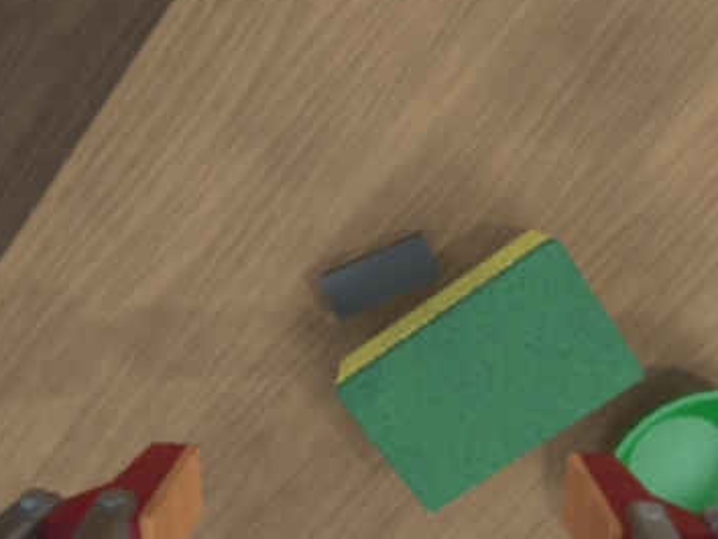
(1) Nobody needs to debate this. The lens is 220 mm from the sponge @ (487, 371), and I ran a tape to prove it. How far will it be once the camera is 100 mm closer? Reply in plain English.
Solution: That would be 120 mm.
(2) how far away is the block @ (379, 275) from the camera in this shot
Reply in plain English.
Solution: Seen from the camera, the block @ (379, 275) lies at a depth of 238 mm.
